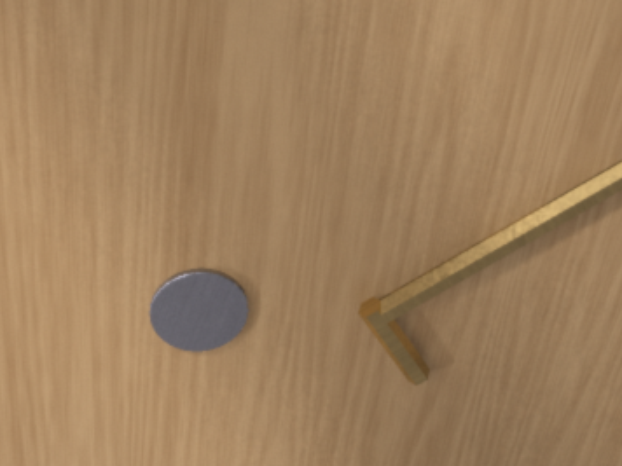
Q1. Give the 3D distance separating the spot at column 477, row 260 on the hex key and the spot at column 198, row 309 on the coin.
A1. Just about 0.063m.

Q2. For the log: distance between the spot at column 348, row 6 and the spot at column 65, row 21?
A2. About 0.052m, straight-line.

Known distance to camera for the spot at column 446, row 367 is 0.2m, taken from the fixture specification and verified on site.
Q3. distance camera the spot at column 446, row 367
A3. 0.2m.

